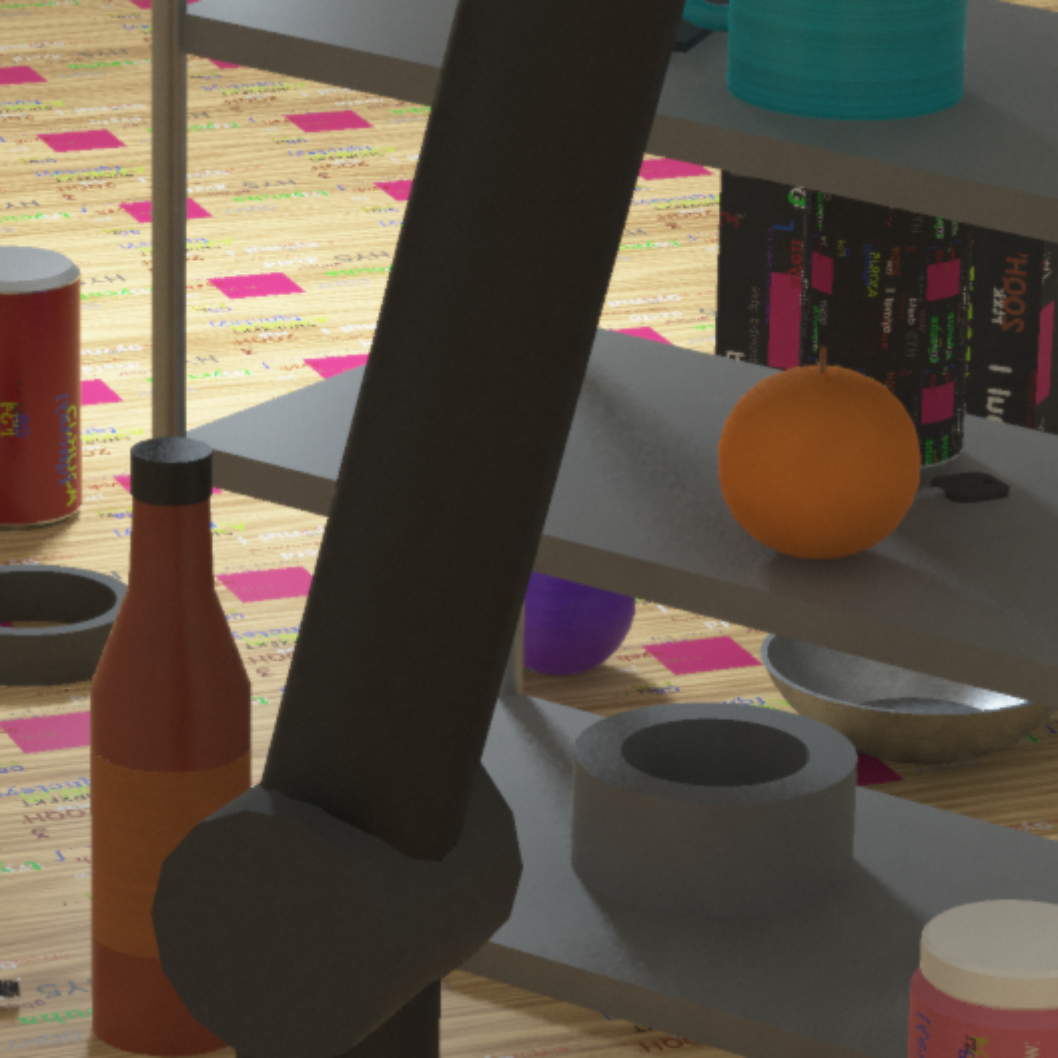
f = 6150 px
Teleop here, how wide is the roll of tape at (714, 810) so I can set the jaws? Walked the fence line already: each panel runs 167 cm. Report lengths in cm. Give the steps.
Depth ≈ 244.3 cm
Edges: (572, 810), (854, 810)
Apparent size = 854 - 572 = 282 px
Real size = depth × apparent size / focal length = 244.3 × 282 / 6150 = 11.2 cm
